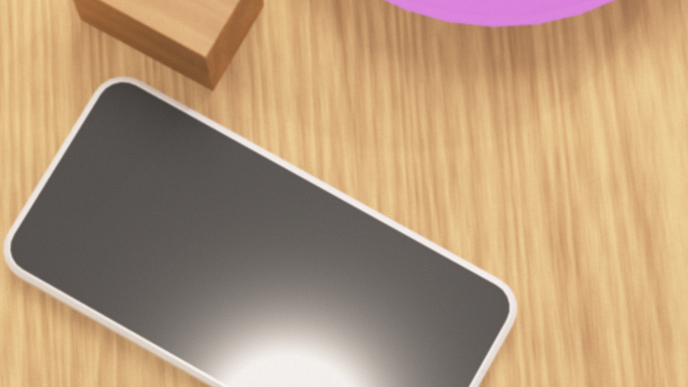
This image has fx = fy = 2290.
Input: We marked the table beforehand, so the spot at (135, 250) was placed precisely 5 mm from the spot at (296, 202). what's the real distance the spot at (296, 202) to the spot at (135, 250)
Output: 5 mm can't be right. It looks like about 5 centimetres.
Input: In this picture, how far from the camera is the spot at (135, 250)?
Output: 68 centimetres
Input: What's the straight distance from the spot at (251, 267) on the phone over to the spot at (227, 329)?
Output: 2 centimetres
